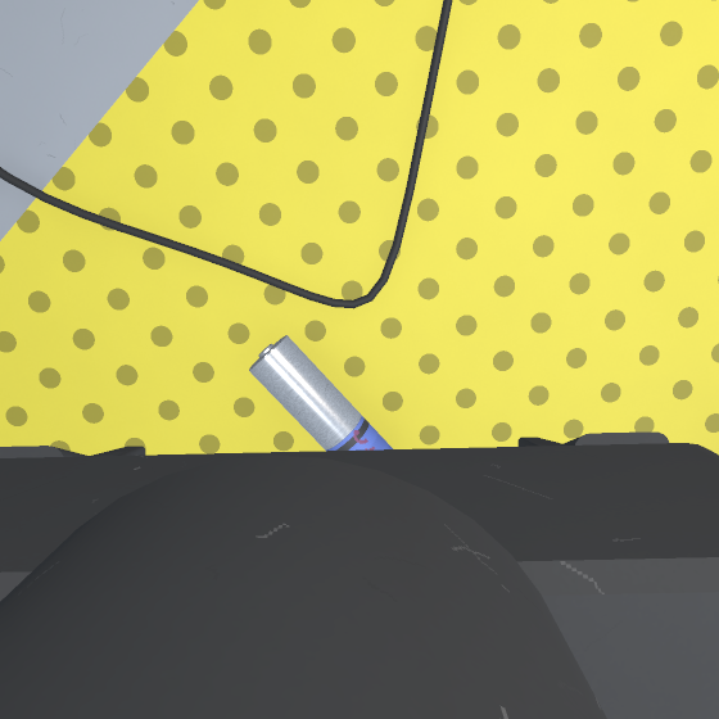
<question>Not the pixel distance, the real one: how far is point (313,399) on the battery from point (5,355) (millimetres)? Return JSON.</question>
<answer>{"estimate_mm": 114}</answer>
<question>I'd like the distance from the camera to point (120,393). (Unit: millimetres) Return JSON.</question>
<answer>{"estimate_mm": 214}</answer>
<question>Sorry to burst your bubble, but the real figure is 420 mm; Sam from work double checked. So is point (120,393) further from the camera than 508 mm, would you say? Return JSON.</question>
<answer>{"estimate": false}</answer>
